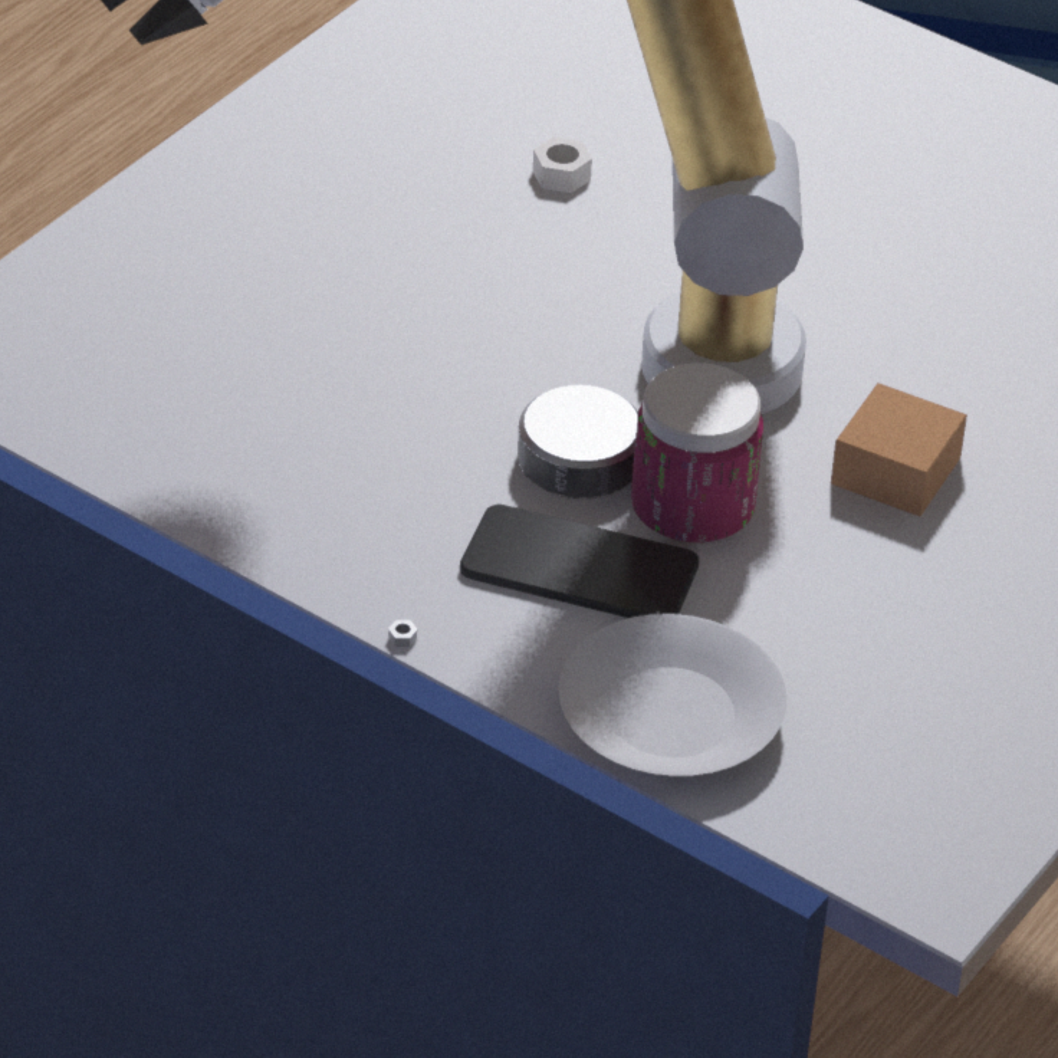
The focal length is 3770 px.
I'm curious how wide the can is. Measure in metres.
Around 0.08 metres

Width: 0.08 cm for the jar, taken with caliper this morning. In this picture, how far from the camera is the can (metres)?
Around 2.53 metres

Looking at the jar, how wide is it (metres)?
That 0.08 cm doesn't fit this picture. I'd estimate 0.08 metres.

